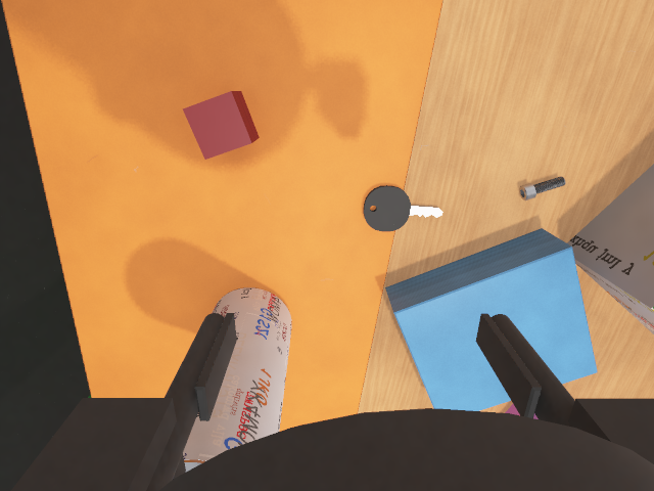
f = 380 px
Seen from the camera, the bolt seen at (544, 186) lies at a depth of 22.2 centimetres.
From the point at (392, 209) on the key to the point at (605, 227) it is 12.4 centimetres.
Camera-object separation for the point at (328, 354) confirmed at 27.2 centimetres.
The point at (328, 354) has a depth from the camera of 27.2 centimetres.
